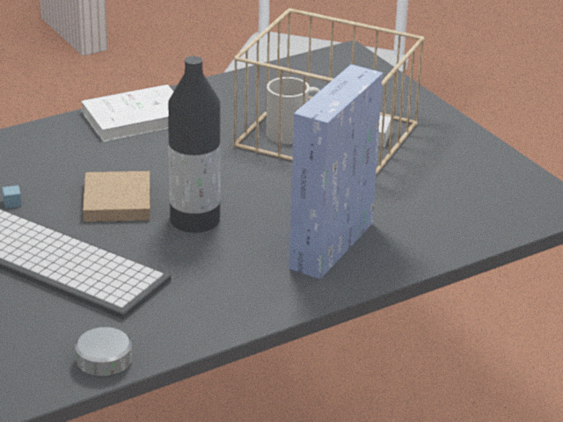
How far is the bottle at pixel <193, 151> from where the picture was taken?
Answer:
2.43 m
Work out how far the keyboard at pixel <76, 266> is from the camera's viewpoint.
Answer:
2.39 m
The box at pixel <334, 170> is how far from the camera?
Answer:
2.33 m
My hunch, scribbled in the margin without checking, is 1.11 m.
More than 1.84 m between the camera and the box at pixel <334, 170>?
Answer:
Yes
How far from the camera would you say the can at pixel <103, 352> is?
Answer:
2.17 m
